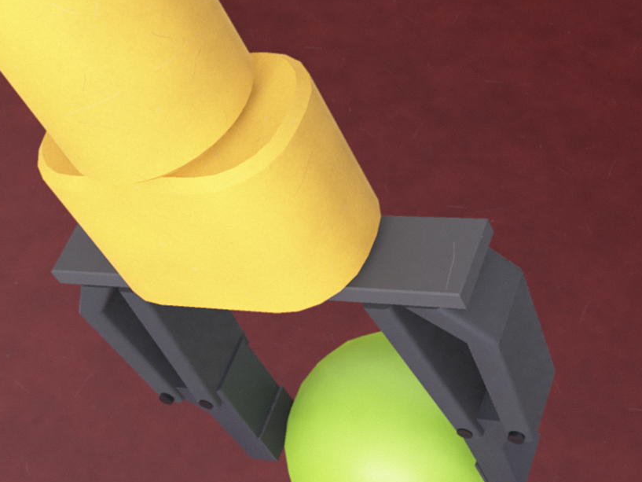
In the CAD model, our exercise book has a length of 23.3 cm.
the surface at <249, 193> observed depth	30.2 cm
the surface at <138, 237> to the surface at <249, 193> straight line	3.9 cm
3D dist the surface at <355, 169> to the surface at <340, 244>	1.9 cm
